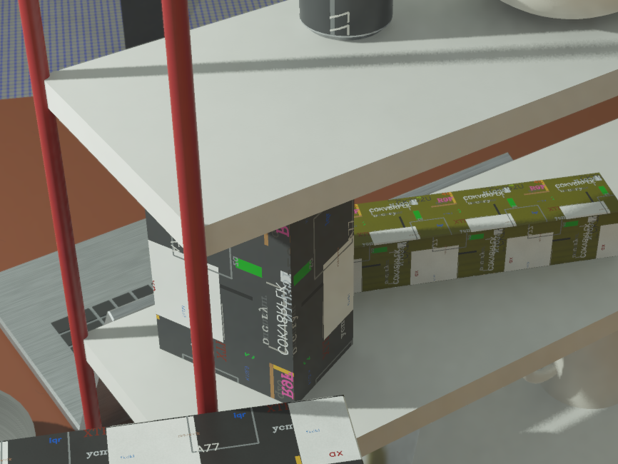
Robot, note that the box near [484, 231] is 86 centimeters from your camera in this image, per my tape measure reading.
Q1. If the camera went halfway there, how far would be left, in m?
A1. That would be 0.43 meters.

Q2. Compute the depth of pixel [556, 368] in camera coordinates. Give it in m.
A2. That's 1.036 meters.

